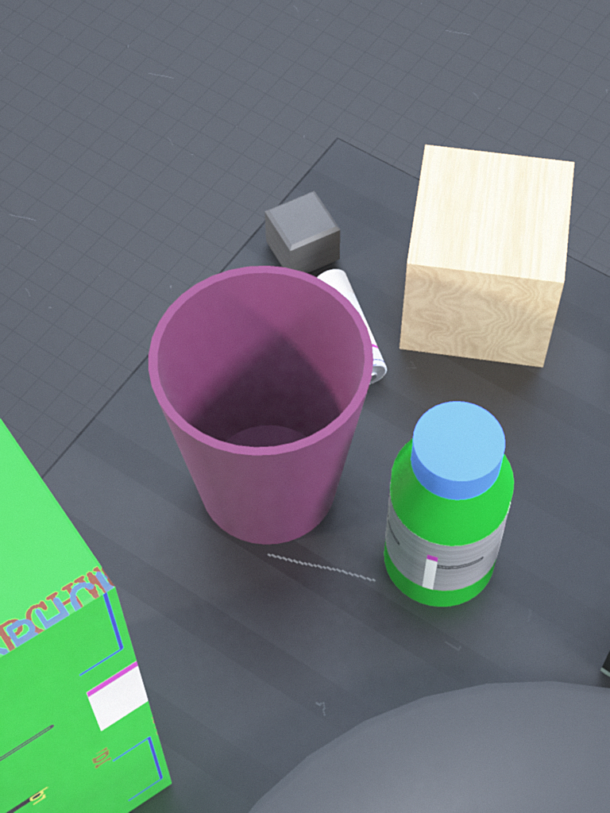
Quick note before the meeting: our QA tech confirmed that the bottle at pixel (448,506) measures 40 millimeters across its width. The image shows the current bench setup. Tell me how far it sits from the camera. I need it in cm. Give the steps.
True size = 4.0 cm, as given
Endpoints: (389, 497), (507, 511)
Apparent size = sqrt((507 - 389)**2 + (511 - 497)**2) = 119 px
Focal length ~ 1460 px
Depth = focal length * true size / apparent size = 1460 * 4.0 / 119 = 49.1 cm
